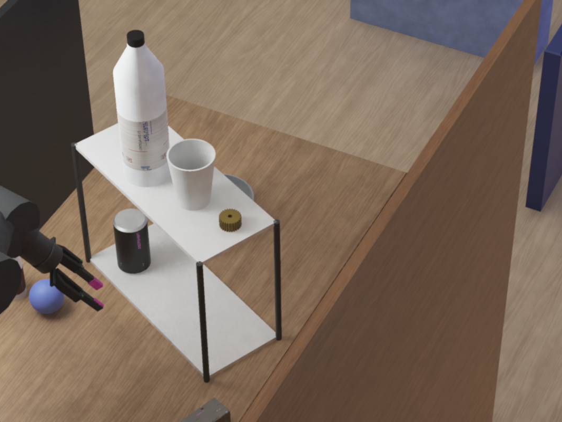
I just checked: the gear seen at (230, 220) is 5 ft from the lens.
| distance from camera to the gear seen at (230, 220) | 5 ft |
